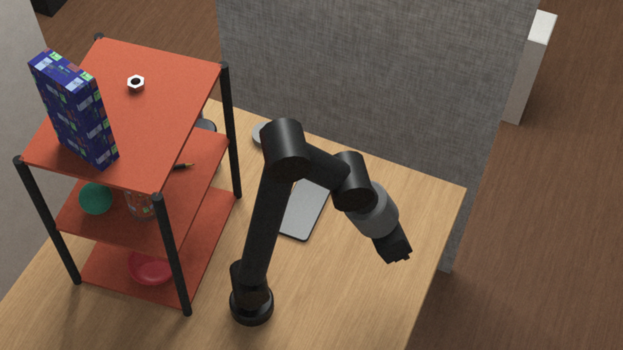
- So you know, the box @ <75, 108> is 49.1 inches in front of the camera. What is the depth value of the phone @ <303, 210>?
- 73.8 inches.
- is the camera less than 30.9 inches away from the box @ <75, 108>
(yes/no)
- No.
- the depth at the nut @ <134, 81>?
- 58.9 inches.
